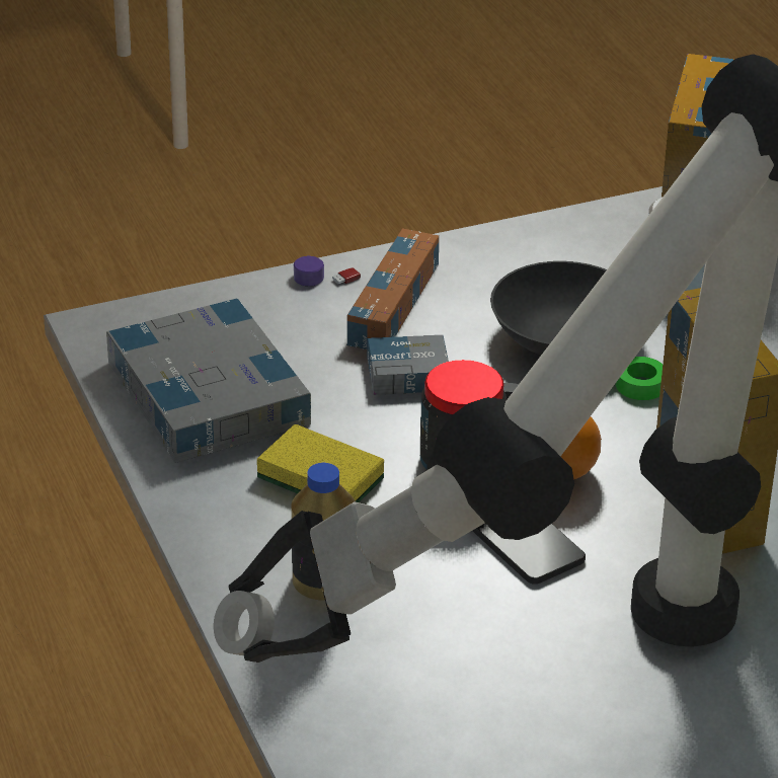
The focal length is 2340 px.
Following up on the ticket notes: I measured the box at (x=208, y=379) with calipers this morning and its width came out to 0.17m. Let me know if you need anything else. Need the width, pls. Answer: 0.17m
